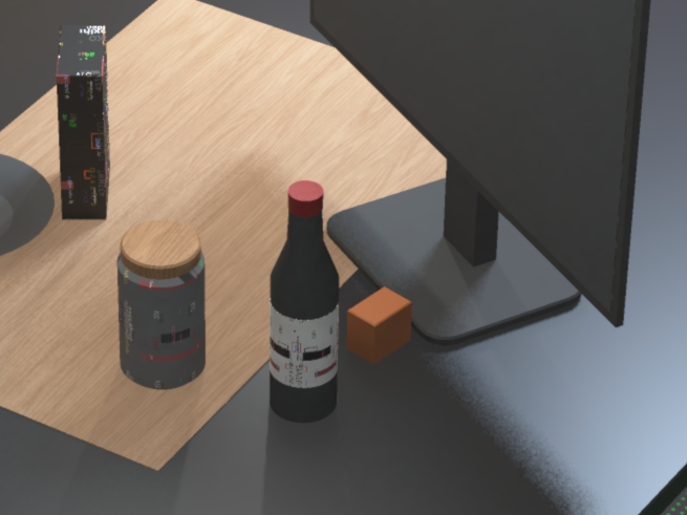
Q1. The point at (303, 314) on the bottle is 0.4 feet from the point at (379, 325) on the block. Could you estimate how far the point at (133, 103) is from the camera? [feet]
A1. 10.1 feet

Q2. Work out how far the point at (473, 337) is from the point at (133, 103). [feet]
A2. 1.5 feet

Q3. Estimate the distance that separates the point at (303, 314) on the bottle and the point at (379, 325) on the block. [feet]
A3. 0.4 feet

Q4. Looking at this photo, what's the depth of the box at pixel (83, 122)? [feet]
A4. 9.4 feet

